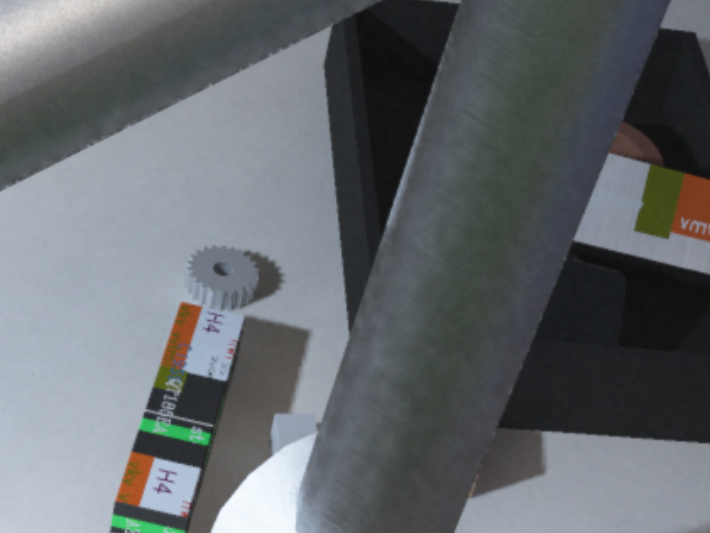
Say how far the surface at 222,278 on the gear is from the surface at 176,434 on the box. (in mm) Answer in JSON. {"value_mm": 181}
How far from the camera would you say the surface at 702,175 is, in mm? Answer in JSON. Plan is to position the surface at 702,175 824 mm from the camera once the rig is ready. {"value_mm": 1520}
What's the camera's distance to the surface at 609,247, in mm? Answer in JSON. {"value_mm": 1332}
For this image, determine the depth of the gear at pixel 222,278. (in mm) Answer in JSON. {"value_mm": 1352}
